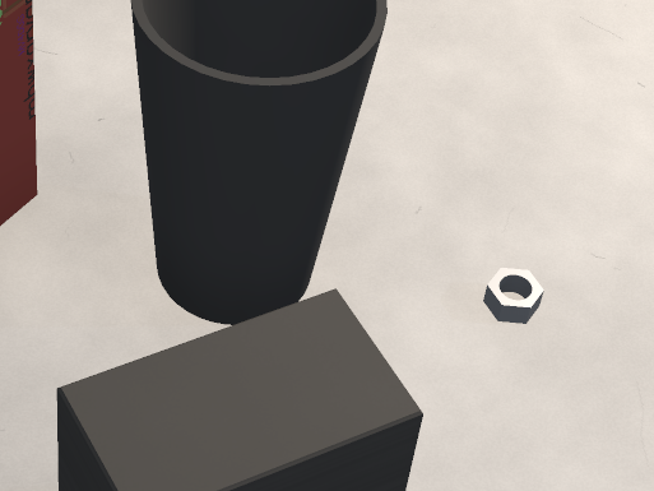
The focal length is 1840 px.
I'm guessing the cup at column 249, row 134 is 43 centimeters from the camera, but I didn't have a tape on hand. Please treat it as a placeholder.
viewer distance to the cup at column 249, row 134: 50.8 centimeters
